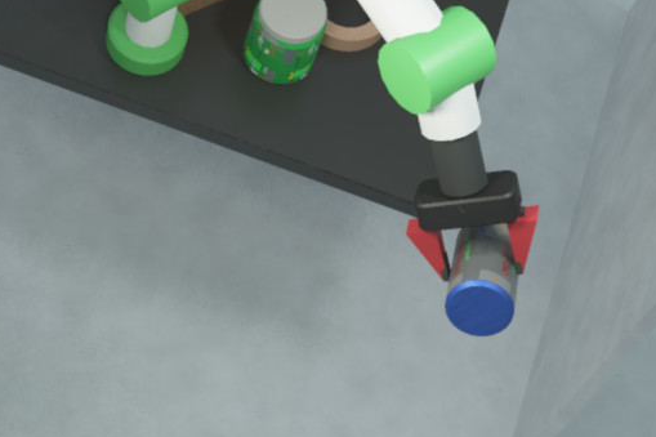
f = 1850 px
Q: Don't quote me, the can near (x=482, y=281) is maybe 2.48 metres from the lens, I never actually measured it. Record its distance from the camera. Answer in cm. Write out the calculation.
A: True size ≈ 6.5 cm
Endpoints: (449, 274), (517, 283)
Size in the image = √((517 - 449)² + (283 - 274)²) = 69 px
Distance = focal length × true size / size in the image = 1850 × 6.5 / 69 = 174.3 cm
